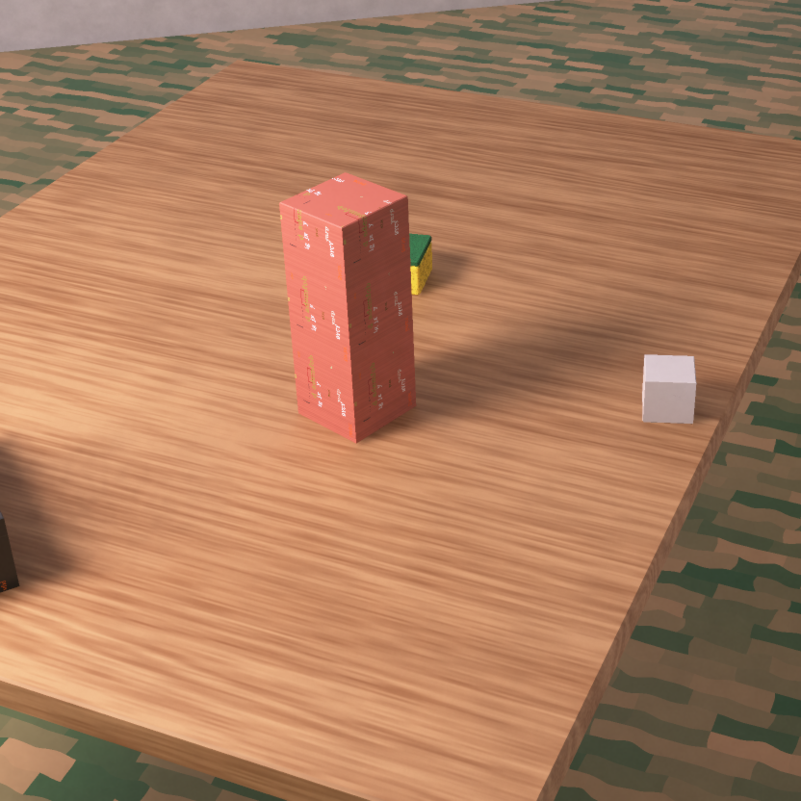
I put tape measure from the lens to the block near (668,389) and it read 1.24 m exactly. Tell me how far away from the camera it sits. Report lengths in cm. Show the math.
Distance from the camera = 124.0 cm, as given
There's nothing to calculate: the depth is 124.0 cm.
